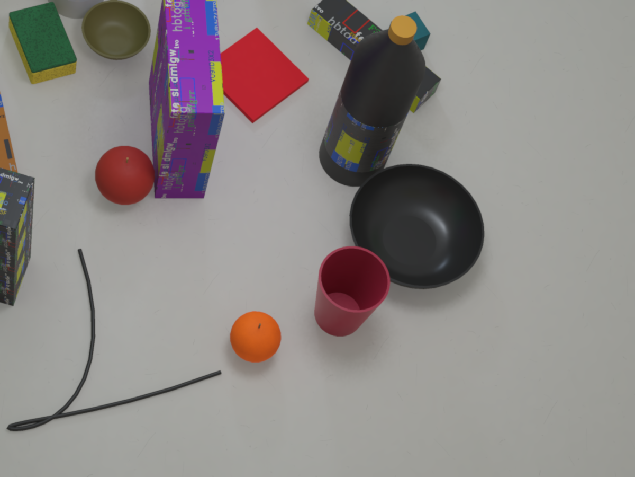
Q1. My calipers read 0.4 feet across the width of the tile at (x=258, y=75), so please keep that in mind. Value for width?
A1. 0.4 feet

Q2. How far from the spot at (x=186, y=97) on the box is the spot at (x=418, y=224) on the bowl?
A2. 1.5 feet

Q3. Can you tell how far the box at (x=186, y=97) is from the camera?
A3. 7.6 feet

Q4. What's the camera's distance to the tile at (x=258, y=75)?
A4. 8.7 feet

